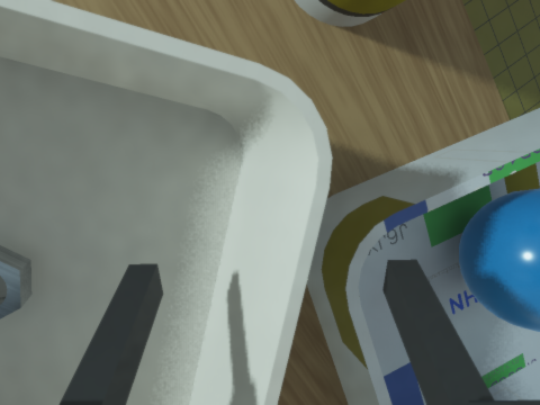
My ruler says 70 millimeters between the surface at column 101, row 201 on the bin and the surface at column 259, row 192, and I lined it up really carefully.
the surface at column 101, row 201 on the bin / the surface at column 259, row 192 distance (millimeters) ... 70
